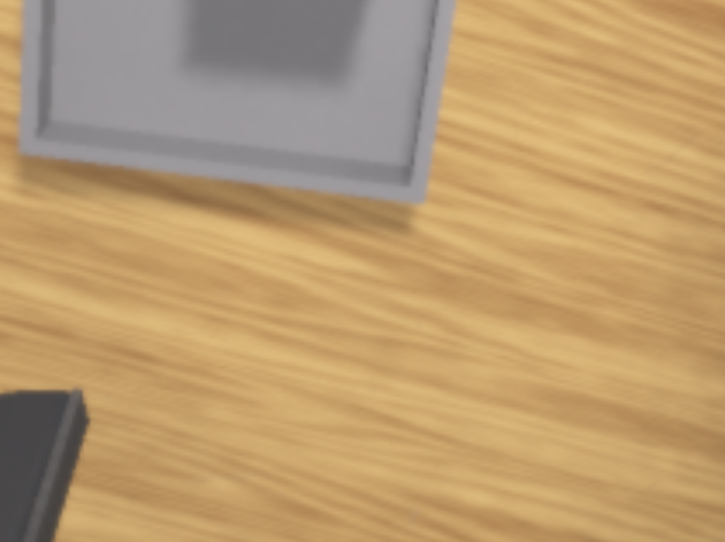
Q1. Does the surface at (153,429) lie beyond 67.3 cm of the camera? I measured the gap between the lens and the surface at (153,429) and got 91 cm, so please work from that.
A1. Yes

